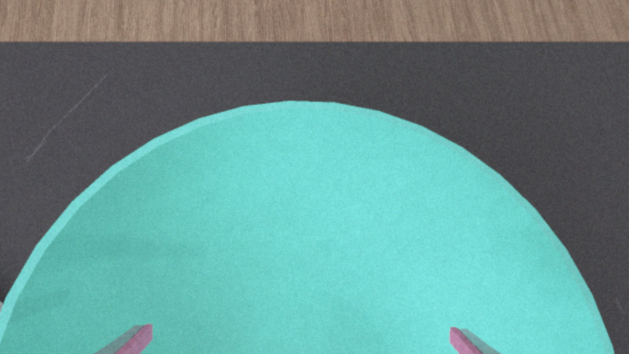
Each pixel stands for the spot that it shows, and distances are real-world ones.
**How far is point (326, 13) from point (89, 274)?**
128.4 cm

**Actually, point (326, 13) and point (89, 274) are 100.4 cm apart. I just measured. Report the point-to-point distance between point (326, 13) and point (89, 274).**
100.4 cm

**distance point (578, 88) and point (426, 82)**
6.4 cm

